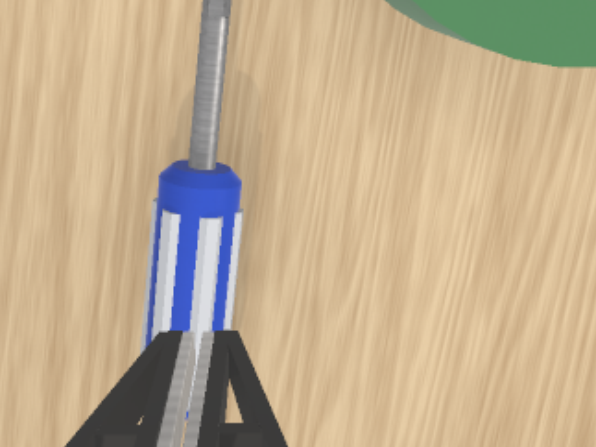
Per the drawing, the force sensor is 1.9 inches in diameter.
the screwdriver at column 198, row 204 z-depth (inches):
7.8
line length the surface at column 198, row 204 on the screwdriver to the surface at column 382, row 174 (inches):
2.1
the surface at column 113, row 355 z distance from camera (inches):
9.1
